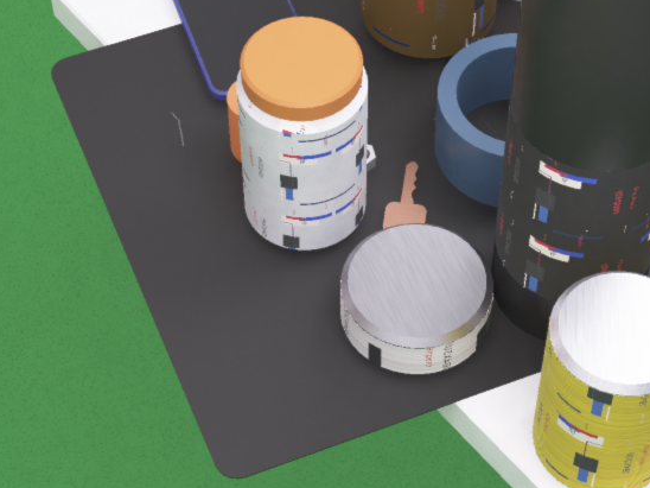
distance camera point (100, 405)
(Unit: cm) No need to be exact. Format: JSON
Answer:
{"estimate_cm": 174}
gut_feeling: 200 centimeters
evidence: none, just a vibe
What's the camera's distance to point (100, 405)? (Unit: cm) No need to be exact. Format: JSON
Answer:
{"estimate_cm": 174}
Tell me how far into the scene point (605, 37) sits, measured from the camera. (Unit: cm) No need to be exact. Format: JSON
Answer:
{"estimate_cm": 83}
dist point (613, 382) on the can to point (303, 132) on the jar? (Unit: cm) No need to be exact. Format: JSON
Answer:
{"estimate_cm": 22}
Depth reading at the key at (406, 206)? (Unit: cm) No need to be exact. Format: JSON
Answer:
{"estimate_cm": 107}
